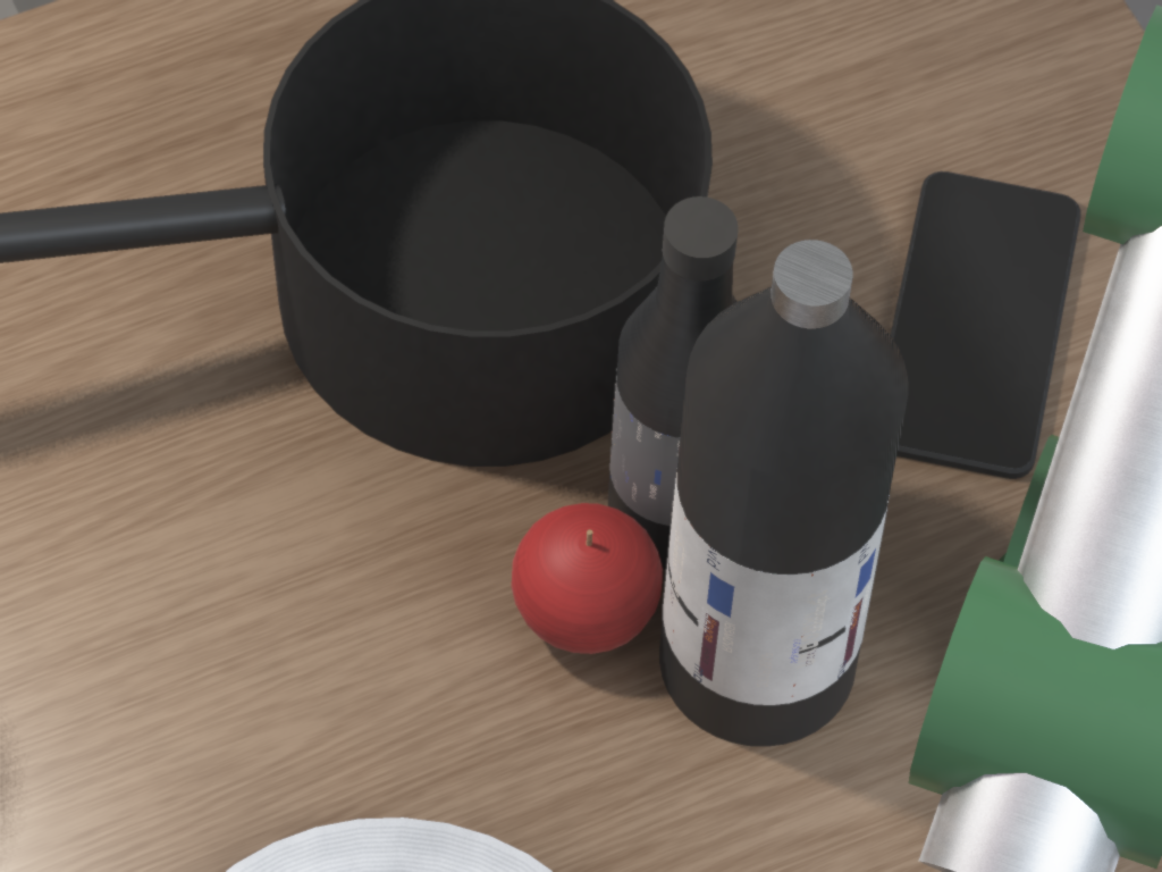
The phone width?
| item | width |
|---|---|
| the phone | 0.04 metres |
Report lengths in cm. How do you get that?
True span = 4.0 cm (from the question)
There's nothing to calculate: the width is 4.0 cm.
